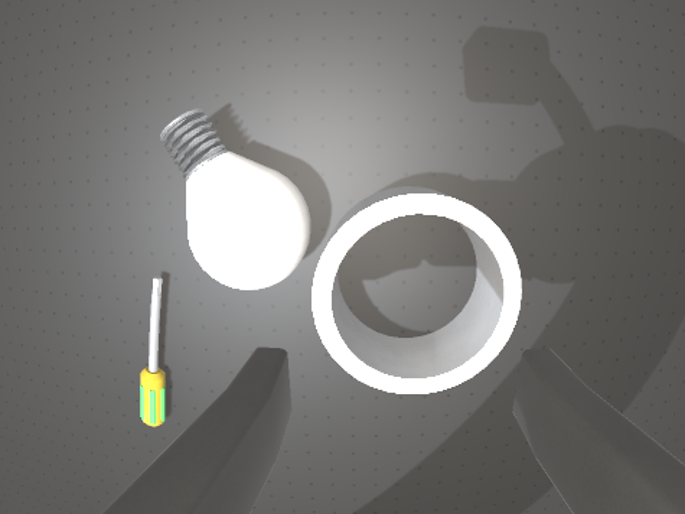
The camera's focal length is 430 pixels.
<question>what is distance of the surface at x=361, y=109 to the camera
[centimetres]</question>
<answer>21.1 centimetres</answer>
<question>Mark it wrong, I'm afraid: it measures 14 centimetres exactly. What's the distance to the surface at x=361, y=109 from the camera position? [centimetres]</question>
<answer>14 centimetres</answer>
